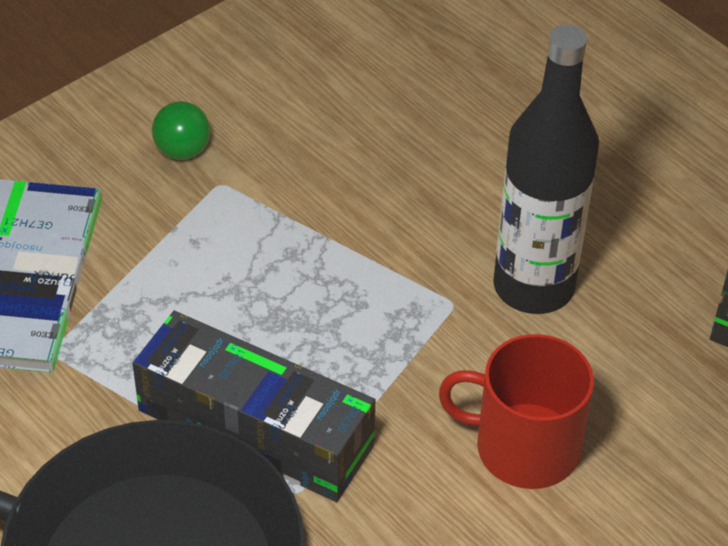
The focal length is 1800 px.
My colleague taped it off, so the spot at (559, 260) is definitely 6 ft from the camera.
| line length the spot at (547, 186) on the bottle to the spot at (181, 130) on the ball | 1.5 ft |
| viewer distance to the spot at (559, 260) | 6 ft |
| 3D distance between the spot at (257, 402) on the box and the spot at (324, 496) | 0.4 ft |
